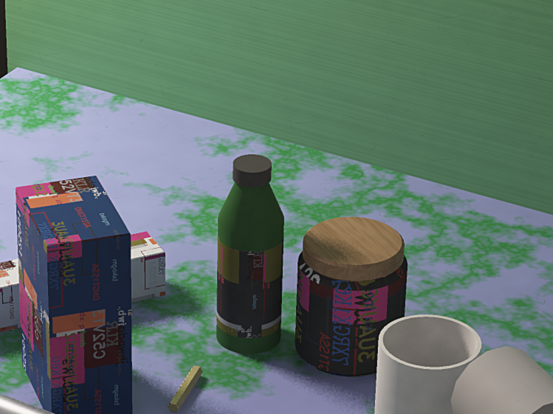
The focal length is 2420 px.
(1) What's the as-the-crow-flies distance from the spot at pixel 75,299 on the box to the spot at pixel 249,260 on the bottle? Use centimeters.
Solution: 17
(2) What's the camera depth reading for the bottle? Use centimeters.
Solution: 188
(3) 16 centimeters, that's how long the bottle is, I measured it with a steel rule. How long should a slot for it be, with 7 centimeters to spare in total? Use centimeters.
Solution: 23
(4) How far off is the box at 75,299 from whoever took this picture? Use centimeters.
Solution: 174
